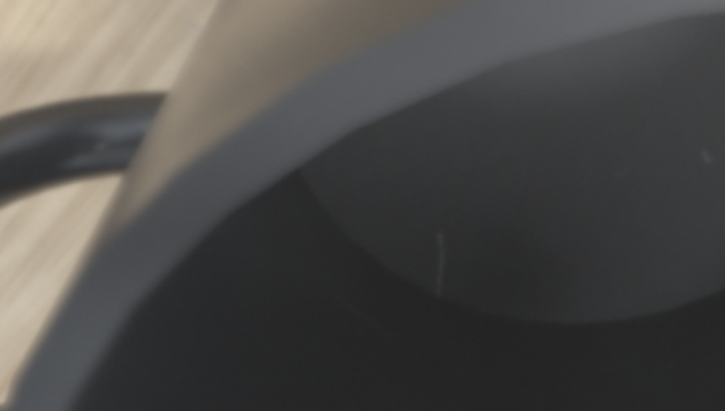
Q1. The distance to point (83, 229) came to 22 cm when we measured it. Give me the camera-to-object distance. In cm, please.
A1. 22 cm

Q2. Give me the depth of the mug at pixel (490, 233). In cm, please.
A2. Approximately 20.7 cm

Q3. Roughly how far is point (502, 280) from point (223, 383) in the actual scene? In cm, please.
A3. Approximately 8.2 cm

